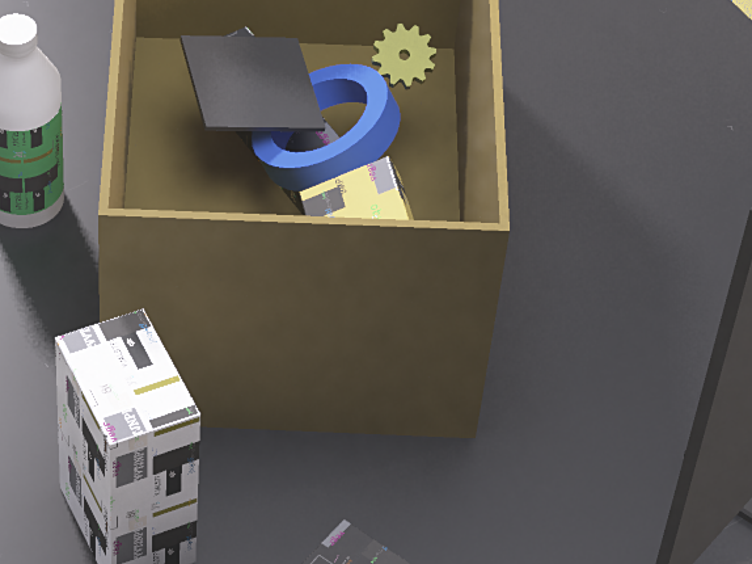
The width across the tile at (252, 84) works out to 0.09 m.
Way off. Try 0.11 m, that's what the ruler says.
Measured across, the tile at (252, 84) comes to 0.11 m.
